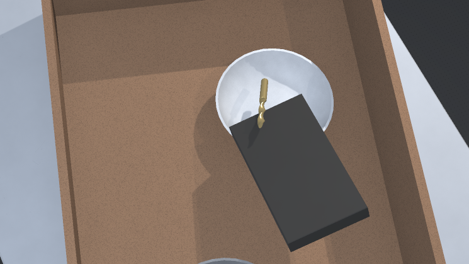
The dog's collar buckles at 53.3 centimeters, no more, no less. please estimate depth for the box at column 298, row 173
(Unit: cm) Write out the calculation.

Physical size ~ 9.7 cm
Opposite edges: (260, 191), (336, 153)
Size in pixels = sqrt((336 - 260)**2 + (191 - 153)**2) = 85 px
Focal length ~ 1000 px
Distance = focal length * physical size / size in pixels = 1000 * 9.7 / 85 = 114.1 cm
